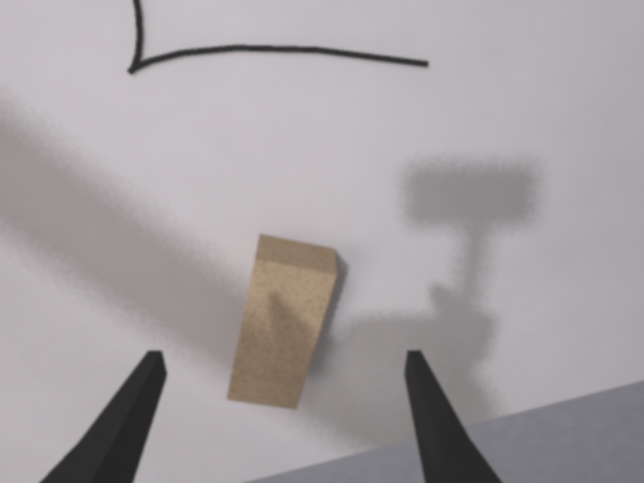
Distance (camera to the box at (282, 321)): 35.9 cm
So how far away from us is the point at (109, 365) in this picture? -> 43.1 cm.
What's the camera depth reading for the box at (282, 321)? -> 35.9 cm.
